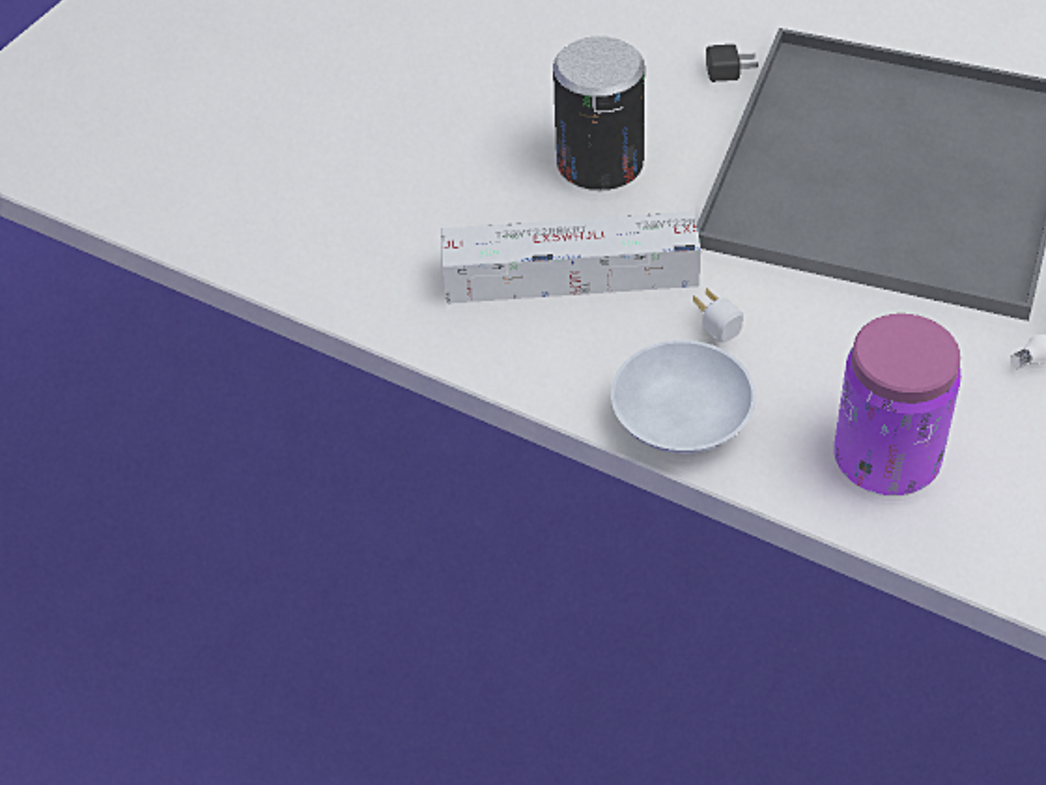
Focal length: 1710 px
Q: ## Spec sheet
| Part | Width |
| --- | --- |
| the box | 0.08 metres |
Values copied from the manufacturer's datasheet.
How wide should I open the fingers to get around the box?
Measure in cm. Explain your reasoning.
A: Actual size ≈ 8.0 cm (your figure)
Answer: 8.0 cm
